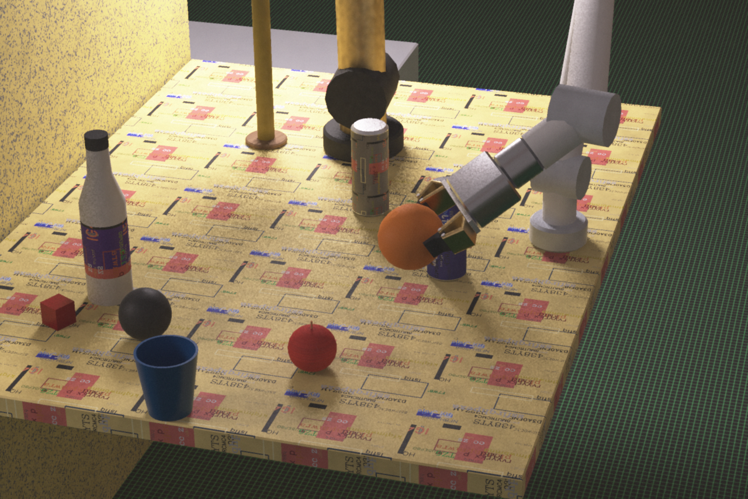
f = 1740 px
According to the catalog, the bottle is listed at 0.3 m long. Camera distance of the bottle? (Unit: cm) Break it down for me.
Actual size: about 30.0 cm (as stated)
Edge pixels: (95, 129), (111, 306)
Size in the image = sqrt((111 - 95)^2 + (306 - 129)^2) = 178 px
Distance from the camera = focal length * actual size / size in the image = 1740 * 30.0 / 178 = 293.3 cm
